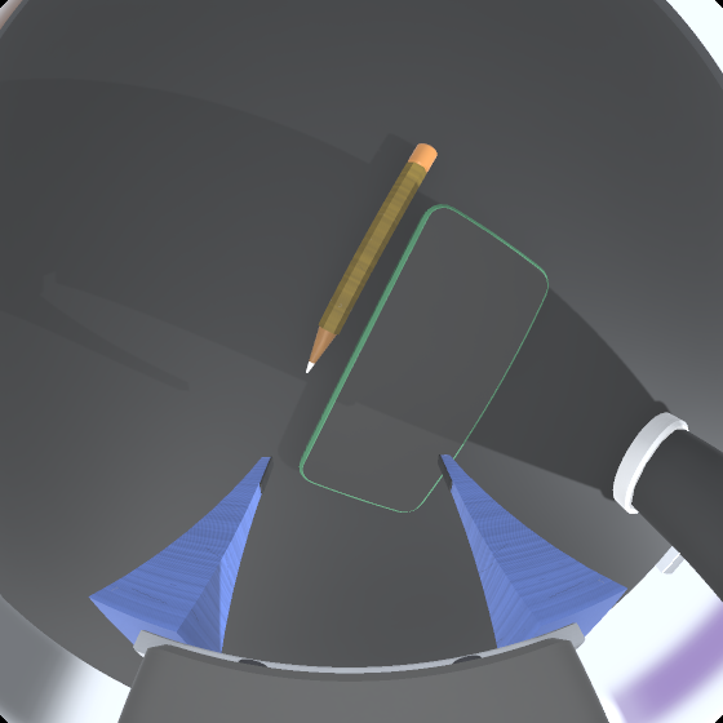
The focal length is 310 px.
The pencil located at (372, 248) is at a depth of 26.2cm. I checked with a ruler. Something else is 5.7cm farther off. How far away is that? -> 31.9cm.
